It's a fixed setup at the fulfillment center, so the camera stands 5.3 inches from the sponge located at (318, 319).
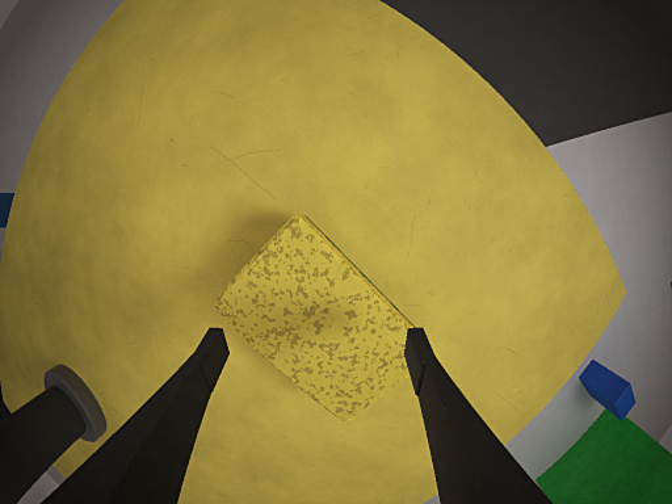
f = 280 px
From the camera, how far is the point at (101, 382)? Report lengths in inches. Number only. 7.2
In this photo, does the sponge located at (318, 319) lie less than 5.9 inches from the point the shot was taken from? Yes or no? Yes.
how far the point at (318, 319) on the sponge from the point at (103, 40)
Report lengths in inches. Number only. 12.4
